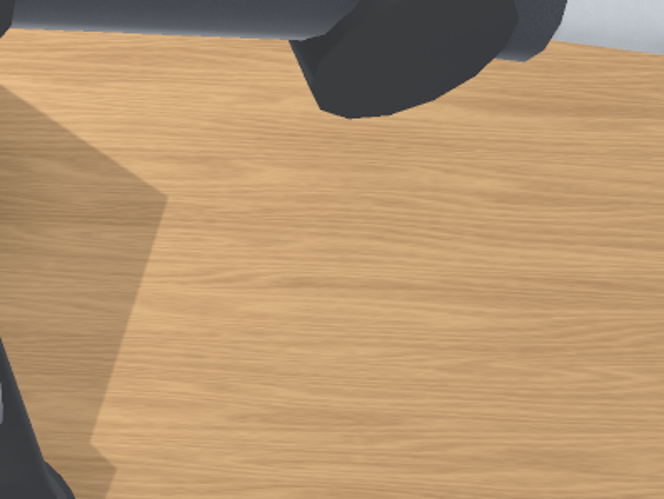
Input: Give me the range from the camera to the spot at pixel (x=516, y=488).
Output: 46.4 inches
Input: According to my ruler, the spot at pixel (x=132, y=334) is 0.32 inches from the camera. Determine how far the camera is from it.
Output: It looks closer to 47.7 inches, so I'd double-check that 0.32 inches.
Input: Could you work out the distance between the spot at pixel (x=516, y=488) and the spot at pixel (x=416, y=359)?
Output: 3.4 inches
